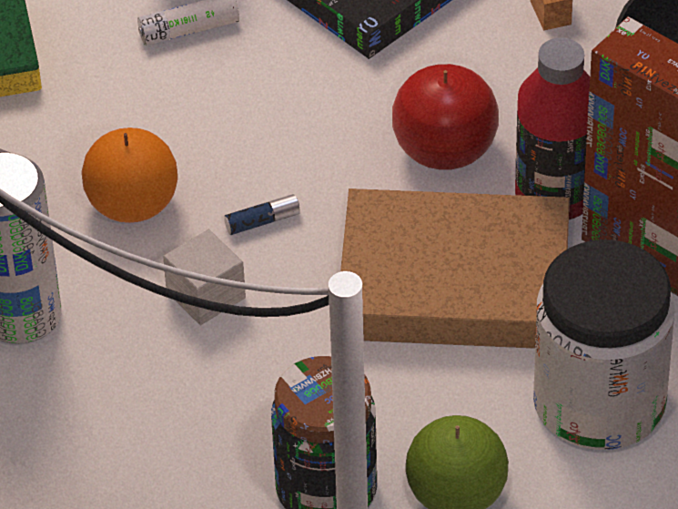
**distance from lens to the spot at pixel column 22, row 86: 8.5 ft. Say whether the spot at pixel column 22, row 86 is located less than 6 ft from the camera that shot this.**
No.

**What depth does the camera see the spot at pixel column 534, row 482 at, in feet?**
~7.6 ft.

